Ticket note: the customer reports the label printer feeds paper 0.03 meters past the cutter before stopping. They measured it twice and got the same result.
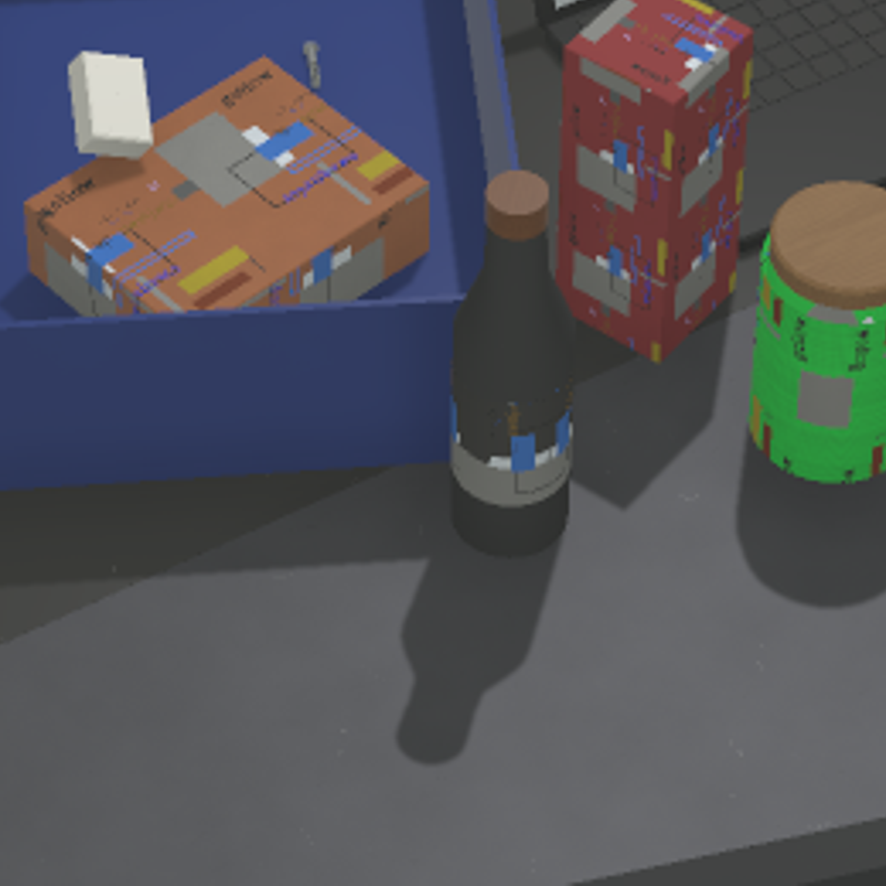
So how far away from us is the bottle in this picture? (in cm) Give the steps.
Actual size ≈ 5.8 cm
Endpoints: (453, 362), (572, 366)
Size in the image = √((572 − 453)² + (366 − 362)²) = 119 px
Focal length ≈ 4350 px
Depth = focal length × actual size ÷ size in the image = 4350 × 5.8 ÷ 119 = 212.0 cm
